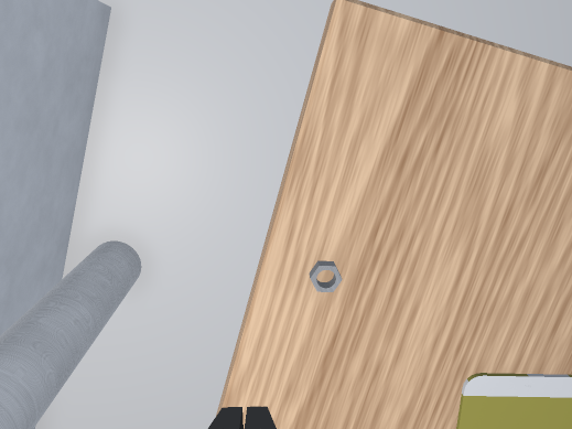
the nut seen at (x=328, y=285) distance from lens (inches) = 9
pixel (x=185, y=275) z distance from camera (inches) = 35
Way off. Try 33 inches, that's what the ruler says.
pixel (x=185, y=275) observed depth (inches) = 33
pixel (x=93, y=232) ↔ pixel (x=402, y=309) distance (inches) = 27
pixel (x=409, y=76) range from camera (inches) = 8
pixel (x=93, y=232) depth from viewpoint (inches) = 32
